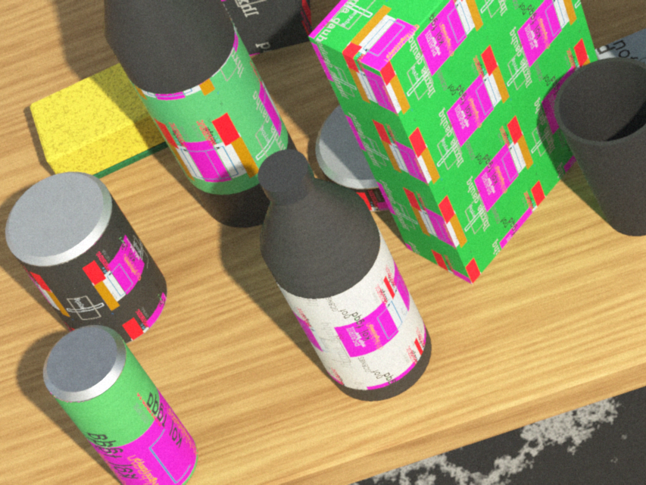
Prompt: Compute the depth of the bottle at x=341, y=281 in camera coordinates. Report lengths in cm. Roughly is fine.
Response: 119 centimeters

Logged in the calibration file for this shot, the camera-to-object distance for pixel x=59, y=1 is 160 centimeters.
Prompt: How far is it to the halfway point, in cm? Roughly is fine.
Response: 80 centimeters

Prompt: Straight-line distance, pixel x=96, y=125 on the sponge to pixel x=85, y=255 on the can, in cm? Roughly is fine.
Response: 18 centimeters

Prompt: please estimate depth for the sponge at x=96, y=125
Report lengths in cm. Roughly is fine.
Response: 146 centimeters

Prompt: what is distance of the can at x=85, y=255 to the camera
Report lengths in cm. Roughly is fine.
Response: 131 centimeters

